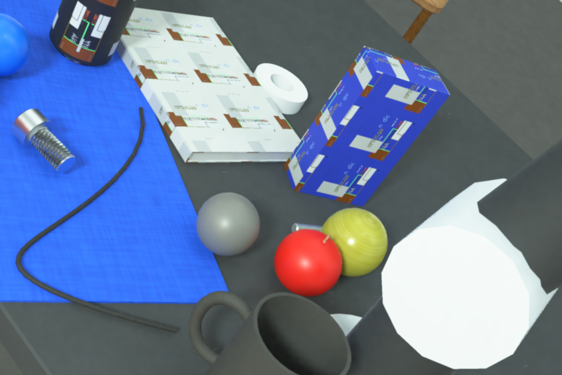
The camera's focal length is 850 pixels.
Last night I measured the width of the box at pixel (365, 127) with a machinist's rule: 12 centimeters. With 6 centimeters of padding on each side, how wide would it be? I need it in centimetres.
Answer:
24
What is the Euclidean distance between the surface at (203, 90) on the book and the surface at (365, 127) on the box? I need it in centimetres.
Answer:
22.3
